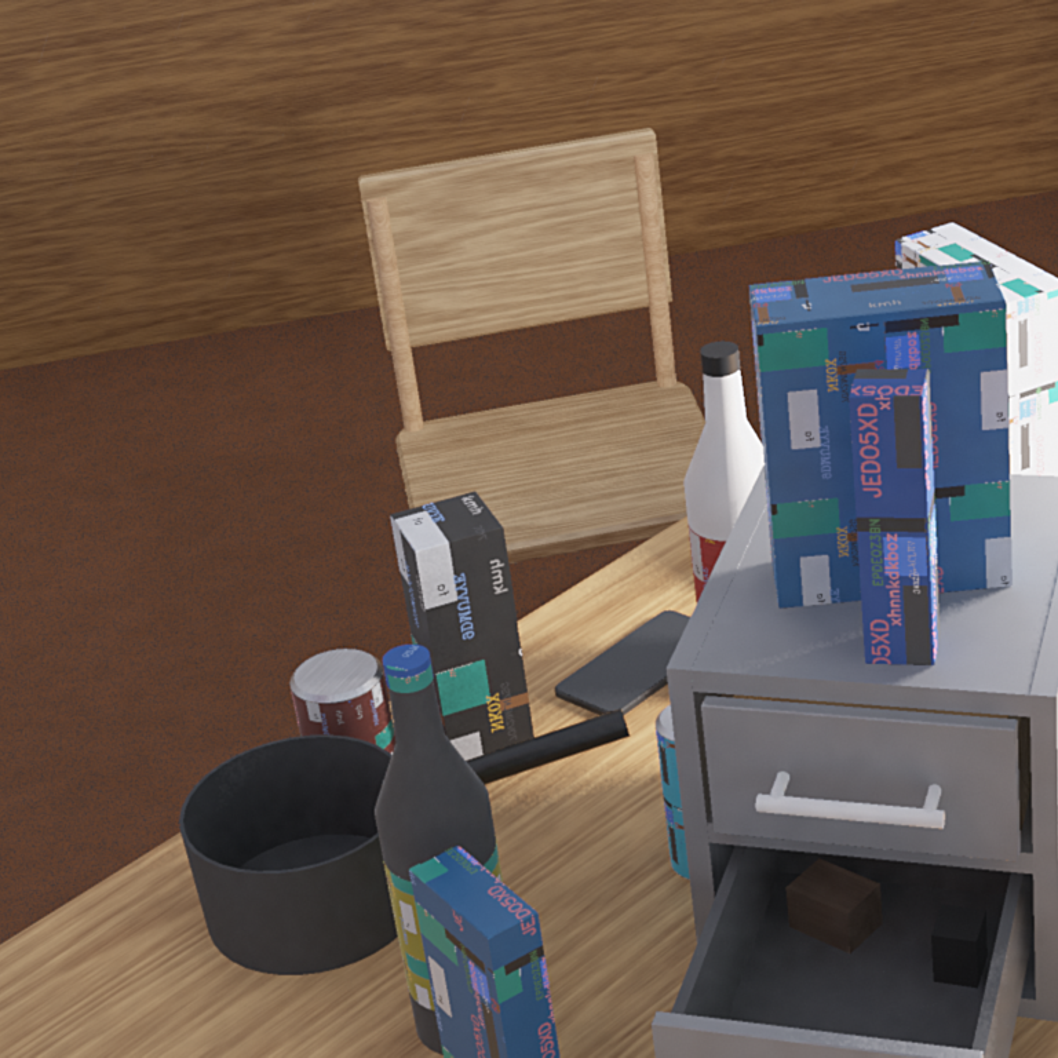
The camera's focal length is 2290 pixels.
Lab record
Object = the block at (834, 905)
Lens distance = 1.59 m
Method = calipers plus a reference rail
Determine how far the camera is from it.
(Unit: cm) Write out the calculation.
Distance ~ 159.0 cm (as stated)
There's nothing to calculate: the depth is 159.0 cm.
